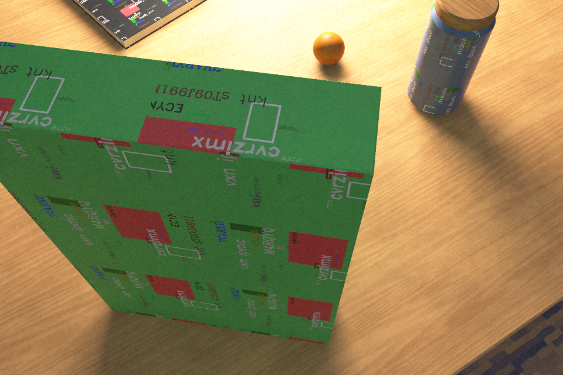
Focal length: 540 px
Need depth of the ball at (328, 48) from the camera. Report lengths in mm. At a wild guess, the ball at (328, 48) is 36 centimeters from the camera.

~653 millimetres

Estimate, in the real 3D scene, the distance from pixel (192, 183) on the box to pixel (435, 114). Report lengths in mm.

~429 millimetres

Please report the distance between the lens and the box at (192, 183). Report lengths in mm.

~281 millimetres

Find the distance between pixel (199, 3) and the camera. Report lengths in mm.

~742 millimetres

